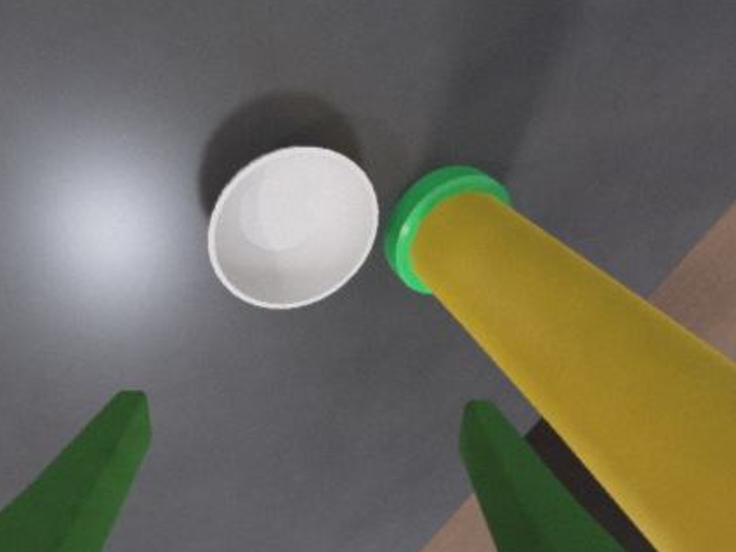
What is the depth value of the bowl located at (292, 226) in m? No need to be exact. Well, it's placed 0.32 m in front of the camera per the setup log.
0.32
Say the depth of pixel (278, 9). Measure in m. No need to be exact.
0.26
